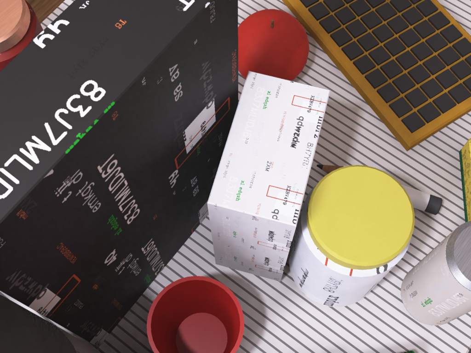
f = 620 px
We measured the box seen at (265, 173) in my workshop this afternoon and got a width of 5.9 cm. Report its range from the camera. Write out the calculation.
Real size = 5.9 cm (as stated)
Edges: (219, 164), (306, 186)
Size in the image = √((306 - 219)² + (186 - 164)²) = 90 px
Distance = focal length × real size / size in the image = 620 × 5.9 / 90 = 40.6 cm
